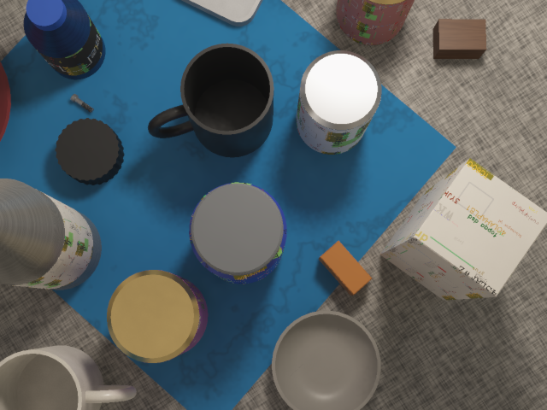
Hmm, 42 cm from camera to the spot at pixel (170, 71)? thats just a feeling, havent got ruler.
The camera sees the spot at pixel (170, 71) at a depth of 85 cm.
